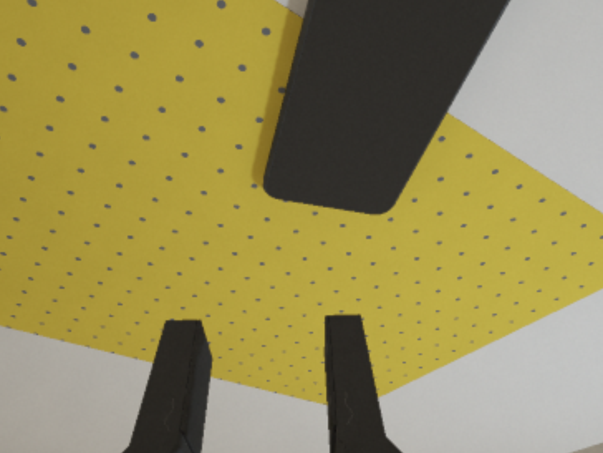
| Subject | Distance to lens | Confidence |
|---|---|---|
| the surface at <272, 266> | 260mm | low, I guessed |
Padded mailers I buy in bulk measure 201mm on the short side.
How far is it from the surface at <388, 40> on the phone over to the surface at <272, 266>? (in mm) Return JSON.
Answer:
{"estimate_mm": 166}
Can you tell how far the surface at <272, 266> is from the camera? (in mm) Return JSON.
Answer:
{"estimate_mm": 303}
